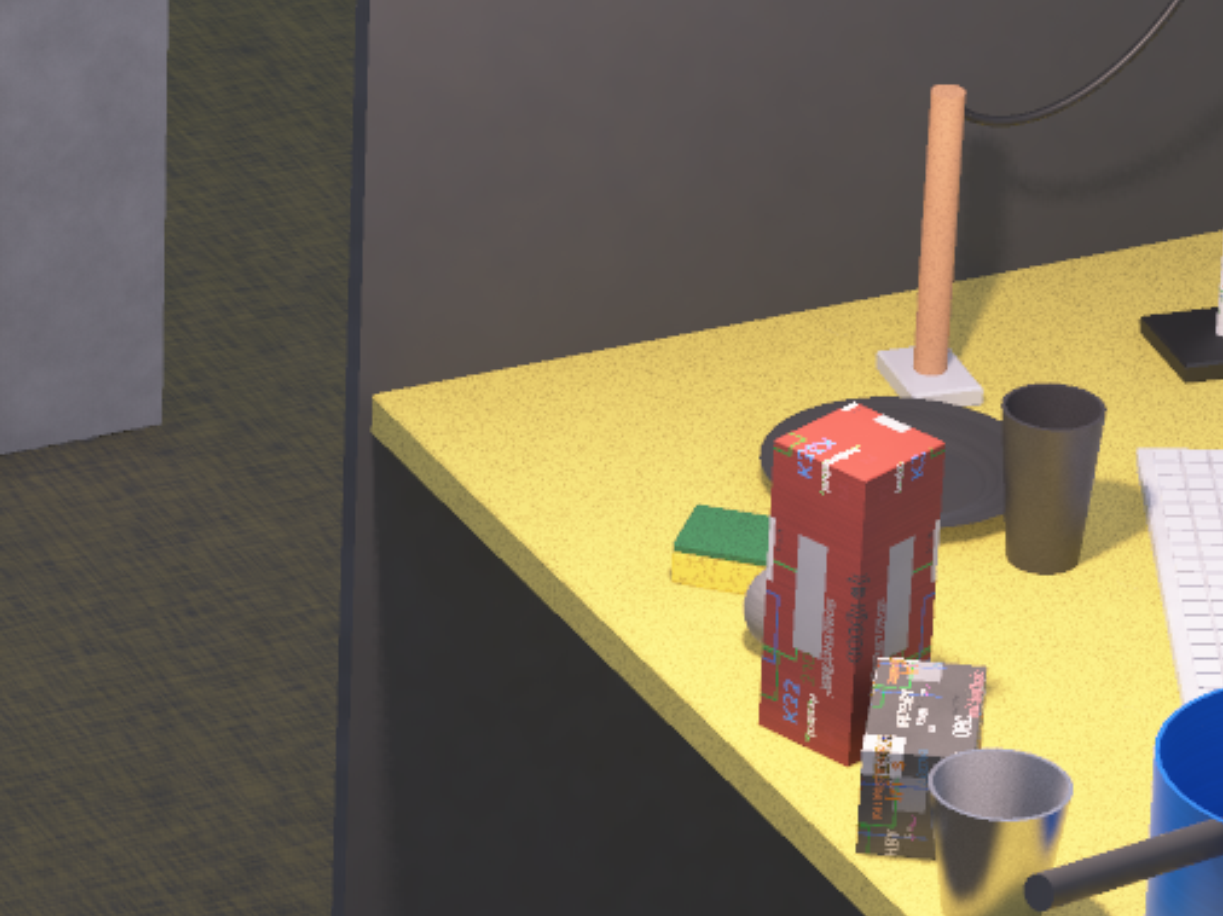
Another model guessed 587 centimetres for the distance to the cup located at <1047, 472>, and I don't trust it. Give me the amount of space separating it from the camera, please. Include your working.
True size ~ 5.7 cm
Endpoints: (1004, 478), (1093, 478)
Size in pixels = 1093 - 1004 = 89 px
Focal length ~ 7620 px
Depth = focal length * true size / size in pixels = 7620 * 5.7 / 89 = 488.0 cm
